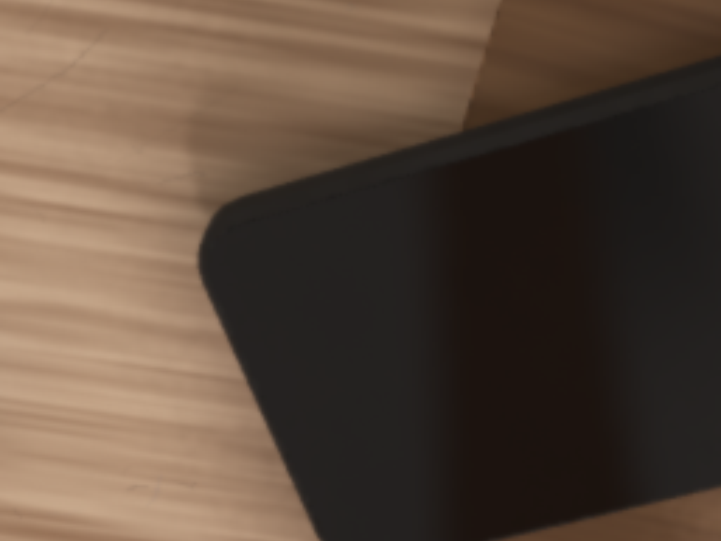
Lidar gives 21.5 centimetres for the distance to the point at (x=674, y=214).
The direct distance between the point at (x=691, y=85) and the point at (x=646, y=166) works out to 1.4 centimetres.
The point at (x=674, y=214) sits 21.5 centimetres from the camera.
